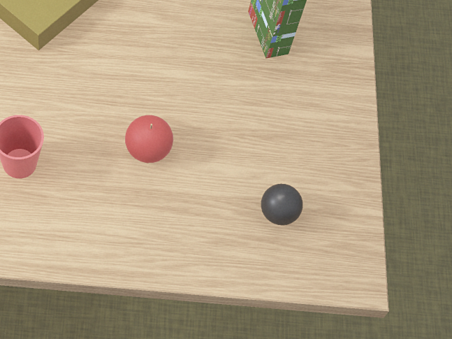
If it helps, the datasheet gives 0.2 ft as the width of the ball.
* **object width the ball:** 0.2 ft
